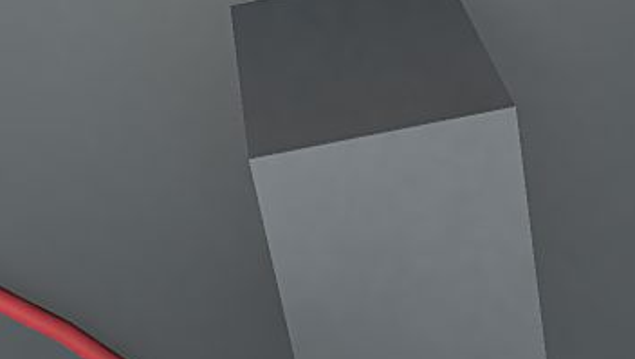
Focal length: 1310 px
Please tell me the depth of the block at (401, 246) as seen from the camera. It's about 6.8 in away.
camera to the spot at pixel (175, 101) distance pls Estimated at 8.3 in.
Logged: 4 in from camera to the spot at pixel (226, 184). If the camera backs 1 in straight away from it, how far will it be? That would be 5 in.
